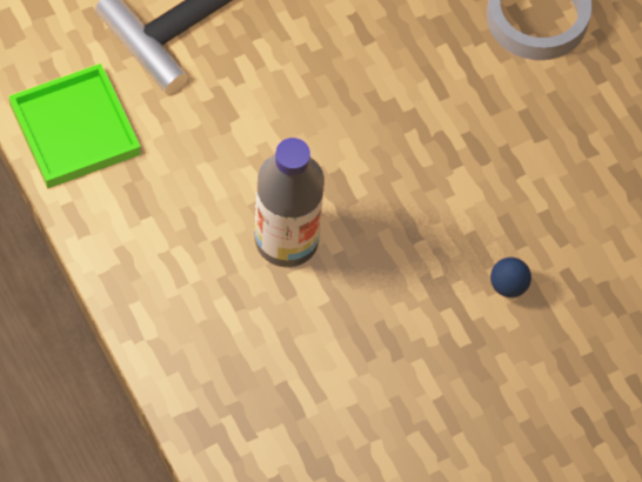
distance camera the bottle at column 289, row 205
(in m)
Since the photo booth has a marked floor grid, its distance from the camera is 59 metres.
About 2.4 metres, going by the photo. Is 59 metres a typo?

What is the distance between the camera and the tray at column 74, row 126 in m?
2.56 metres

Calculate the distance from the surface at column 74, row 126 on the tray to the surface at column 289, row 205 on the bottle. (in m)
0.26 metres

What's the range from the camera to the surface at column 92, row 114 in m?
2.57 metres

